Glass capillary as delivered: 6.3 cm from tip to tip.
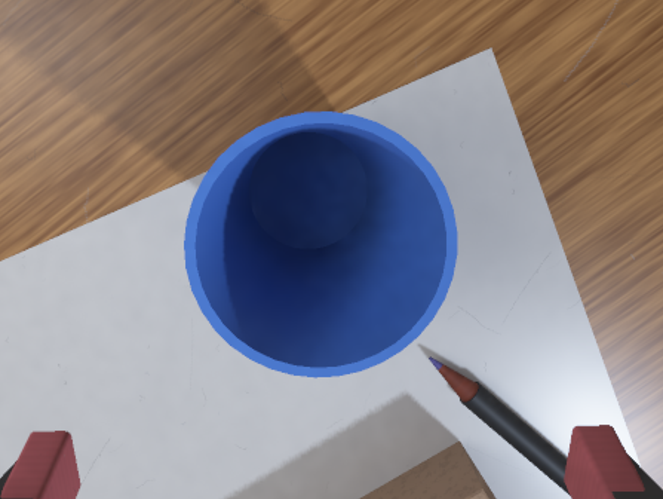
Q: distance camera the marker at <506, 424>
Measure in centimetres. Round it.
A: 32 cm
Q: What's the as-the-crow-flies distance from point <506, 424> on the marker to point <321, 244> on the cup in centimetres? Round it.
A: 11 cm
